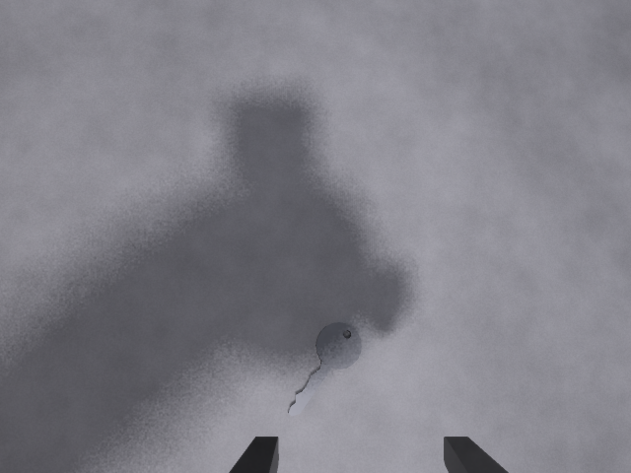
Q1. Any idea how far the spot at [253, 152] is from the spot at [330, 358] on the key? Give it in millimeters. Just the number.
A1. 114

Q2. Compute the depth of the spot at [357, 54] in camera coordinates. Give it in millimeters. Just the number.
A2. 270

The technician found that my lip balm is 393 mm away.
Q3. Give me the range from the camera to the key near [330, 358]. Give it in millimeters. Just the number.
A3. 222

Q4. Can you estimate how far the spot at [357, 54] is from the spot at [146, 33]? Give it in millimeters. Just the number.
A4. 120

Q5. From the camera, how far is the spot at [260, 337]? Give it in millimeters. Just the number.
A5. 224

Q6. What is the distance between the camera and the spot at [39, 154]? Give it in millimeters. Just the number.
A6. 232

